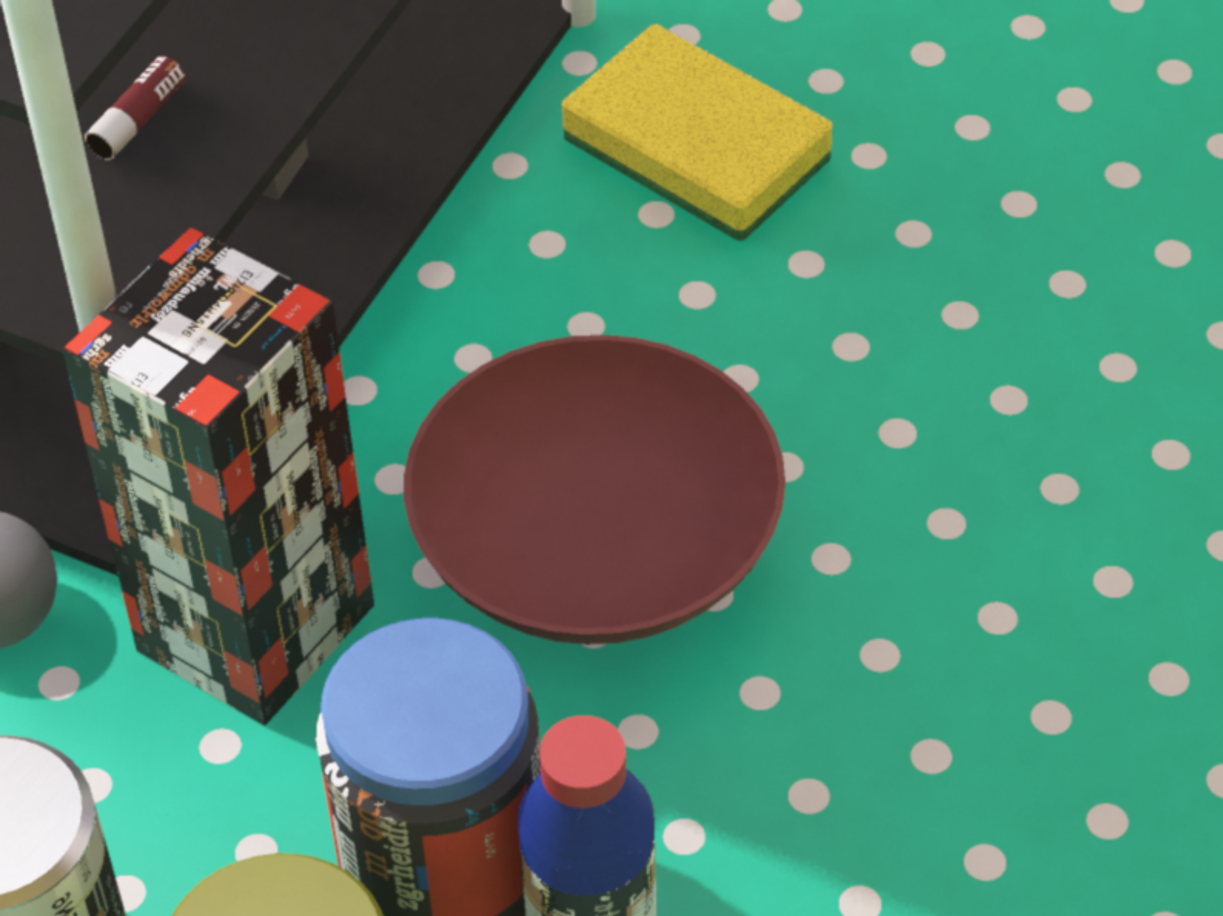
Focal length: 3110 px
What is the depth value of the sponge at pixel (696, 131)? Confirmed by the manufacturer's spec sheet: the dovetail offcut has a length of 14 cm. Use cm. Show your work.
Actual span ≈ 11.1 cm
Endpoints: (598, 72), (797, 189)
Span in pixels = √((797 - 598)² + (189 - 72)²) = 231 px
Depth = focal length × actual span / span in pixels = 3110 × 11.1 / 231 = 149.4 cm
